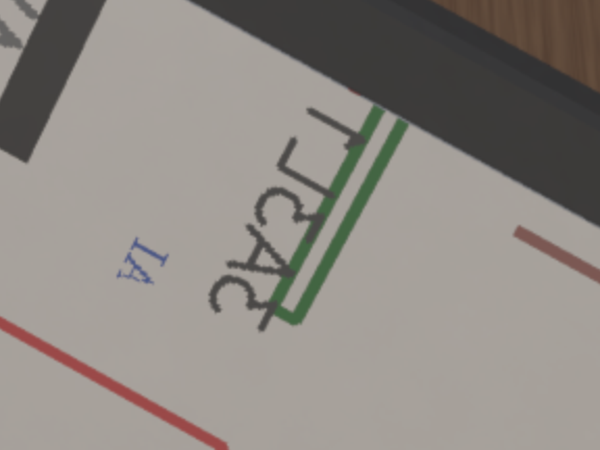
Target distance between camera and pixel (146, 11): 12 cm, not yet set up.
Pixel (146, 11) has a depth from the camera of 27.2 cm.
